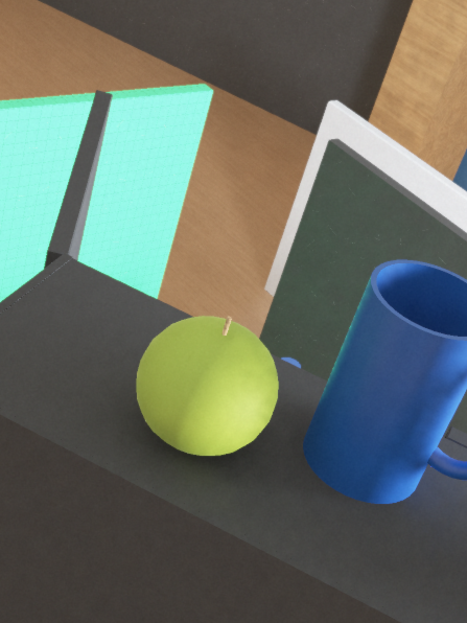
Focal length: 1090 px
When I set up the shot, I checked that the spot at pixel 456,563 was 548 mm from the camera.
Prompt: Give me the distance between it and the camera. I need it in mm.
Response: 548

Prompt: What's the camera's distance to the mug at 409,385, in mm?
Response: 526

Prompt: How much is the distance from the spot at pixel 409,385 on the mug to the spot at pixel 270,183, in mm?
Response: 3838

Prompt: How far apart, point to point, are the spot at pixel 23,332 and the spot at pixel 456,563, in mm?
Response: 266

